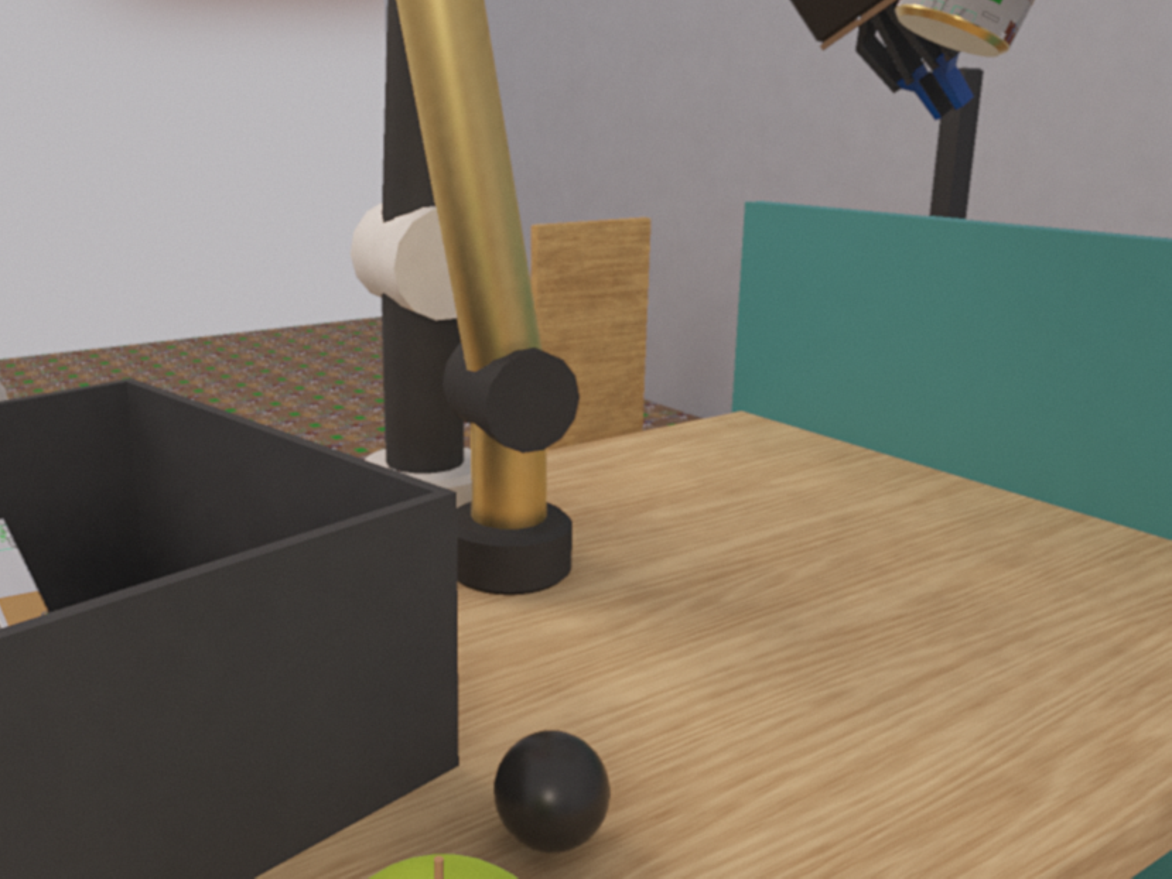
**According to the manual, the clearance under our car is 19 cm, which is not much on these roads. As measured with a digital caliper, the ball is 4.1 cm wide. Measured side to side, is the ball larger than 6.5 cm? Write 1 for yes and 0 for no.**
0

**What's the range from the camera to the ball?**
38.2 cm

